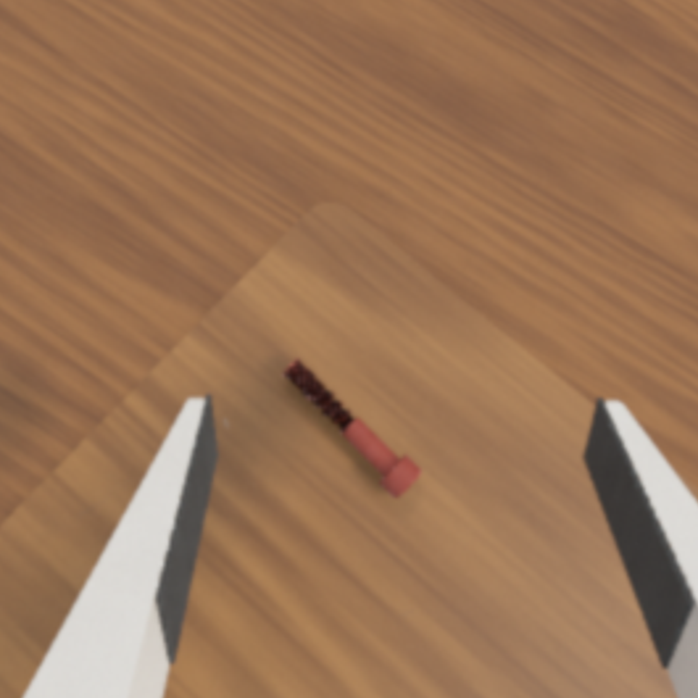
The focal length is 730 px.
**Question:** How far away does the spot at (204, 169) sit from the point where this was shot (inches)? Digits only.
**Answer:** 7.6

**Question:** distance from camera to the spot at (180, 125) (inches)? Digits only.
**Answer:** 7.7

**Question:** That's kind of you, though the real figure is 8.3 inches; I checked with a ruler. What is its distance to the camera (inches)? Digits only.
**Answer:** 8.3

